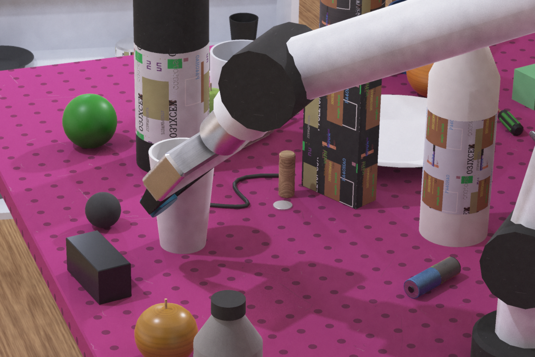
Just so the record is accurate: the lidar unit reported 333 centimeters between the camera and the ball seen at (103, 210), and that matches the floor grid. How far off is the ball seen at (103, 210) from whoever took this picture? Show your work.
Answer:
Depth ≈ 333.0 cm (your figure)
No estimate is needed, so the answer is 333.0 cm.
